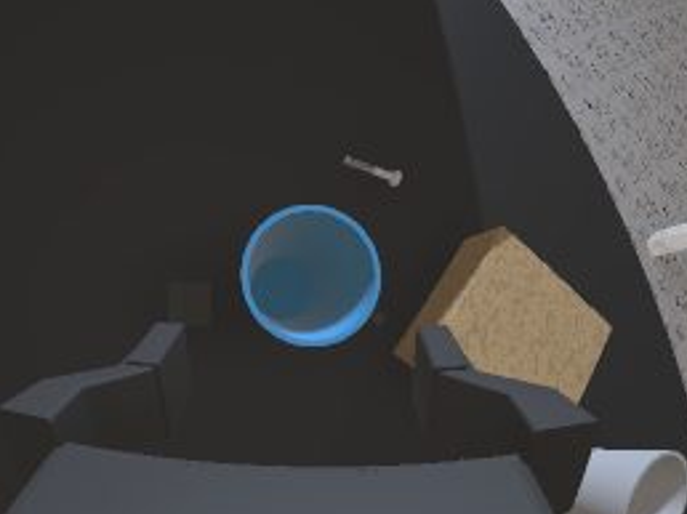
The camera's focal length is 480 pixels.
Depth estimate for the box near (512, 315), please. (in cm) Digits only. 30.1
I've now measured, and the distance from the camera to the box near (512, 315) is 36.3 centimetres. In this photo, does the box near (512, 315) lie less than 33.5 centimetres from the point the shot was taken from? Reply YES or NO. NO.
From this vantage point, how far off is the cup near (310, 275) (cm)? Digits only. 38
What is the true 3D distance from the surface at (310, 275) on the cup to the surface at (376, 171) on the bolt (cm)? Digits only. 10.7
